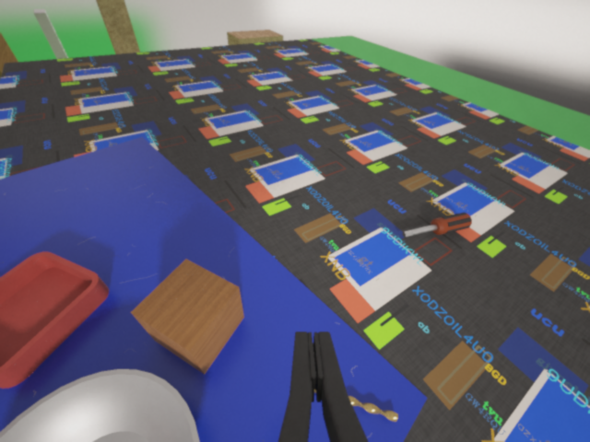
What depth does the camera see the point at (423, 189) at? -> 15.4 inches or so.
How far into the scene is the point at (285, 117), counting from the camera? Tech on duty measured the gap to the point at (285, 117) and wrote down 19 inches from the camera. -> You said it's 19 inches.
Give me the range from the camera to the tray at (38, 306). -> 8.2 inches from the camera.
